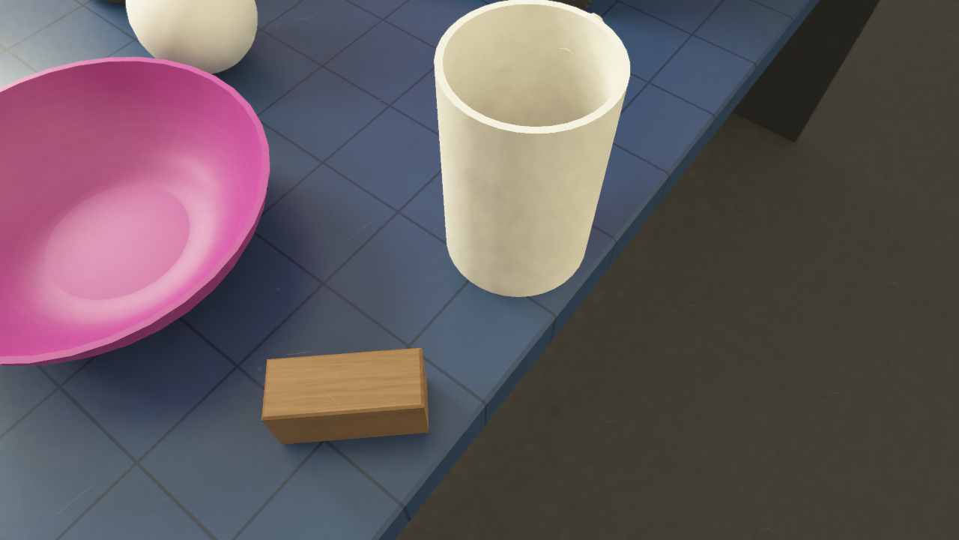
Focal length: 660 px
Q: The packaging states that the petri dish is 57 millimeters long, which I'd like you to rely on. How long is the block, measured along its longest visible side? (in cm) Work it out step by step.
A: Depth ≈ 25.0 cm
Endpoints: (263, 402), (426, 390)
Span in the image = √((426 − 263)² + (402 − 390)²) = 163 px
Real span = depth × span in the image ÷ focal length = 25.0 × 163 ÷ 660 = 6.2 cm
